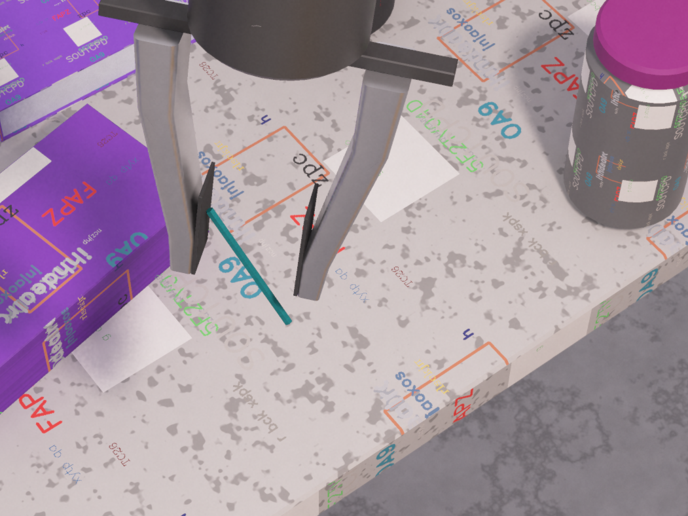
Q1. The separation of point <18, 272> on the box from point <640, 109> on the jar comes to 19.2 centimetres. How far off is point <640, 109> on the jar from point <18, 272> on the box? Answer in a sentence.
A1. A straight line from point <18, 272> on the box to point <640, 109> on the jar would be 19.2 centimetres long.

